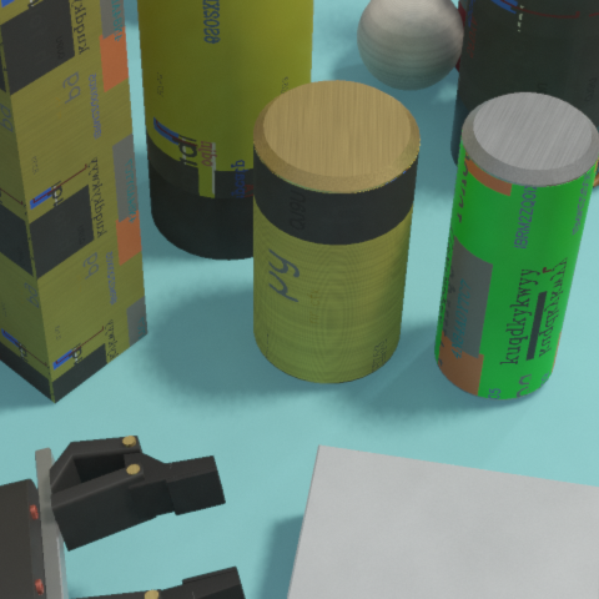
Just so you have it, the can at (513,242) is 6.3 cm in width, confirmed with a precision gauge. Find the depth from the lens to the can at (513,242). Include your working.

Actual span = 6.3 cm, as given
Edge pixels: (448, 237), (576, 255)
Span in the image = √((576 − 448)² + (255 − 237)²) = 129 px
Focal length ≈ 1570 px
Depth = focal length × actual span / span in the image = 1570 × 6.3 / 129 = 76.7 cm
